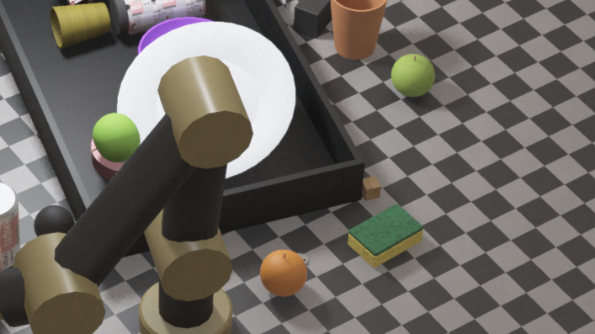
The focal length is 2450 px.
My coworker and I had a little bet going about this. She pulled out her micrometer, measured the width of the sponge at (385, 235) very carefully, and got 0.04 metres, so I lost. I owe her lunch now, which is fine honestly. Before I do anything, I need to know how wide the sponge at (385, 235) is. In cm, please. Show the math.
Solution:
Real size = 4.0 cm (given)
So the width is 4.0 cm.
